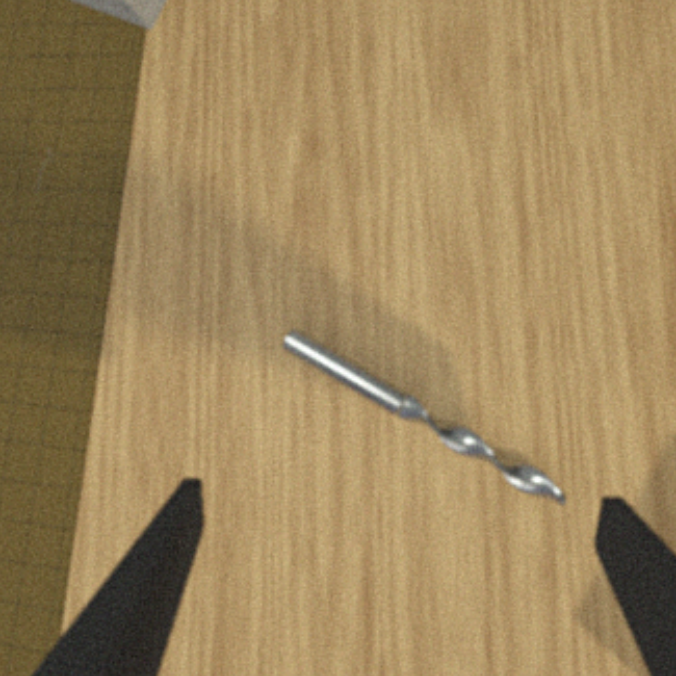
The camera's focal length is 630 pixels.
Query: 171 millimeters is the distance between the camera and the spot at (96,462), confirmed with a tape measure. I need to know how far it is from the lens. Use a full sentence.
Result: Seen from the camera, the spot at (96,462) lies at a depth of 171 millimeters.
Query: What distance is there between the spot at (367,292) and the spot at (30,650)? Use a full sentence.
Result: The 3D distance between the spot at (367,292) and the spot at (30,650) comes to 126 millimeters.
